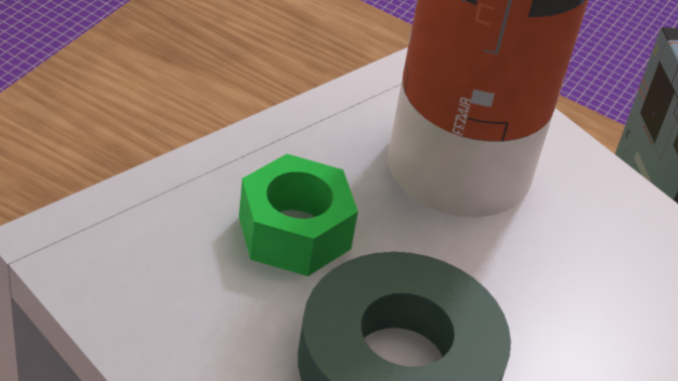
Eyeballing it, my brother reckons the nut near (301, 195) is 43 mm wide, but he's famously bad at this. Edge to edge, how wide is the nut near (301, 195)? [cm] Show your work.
Depth ≈ 47.2 cm
Edge pixels: (239, 198), (354, 231)
Apparent span = √((354 − 239)² + (231 − 198)²) = 120 px
Focal length ≈ 1290 px
Physical span = depth × apparent span / focal length = 47.2 × 120 / 1290 = 4.4 cm
